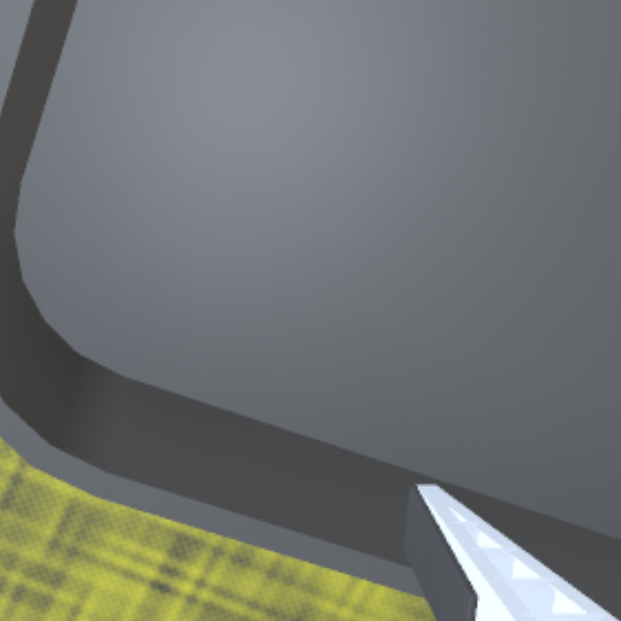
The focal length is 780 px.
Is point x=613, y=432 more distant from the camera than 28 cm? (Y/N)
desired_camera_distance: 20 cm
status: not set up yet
N.

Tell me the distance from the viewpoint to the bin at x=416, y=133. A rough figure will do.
Around 19 cm.

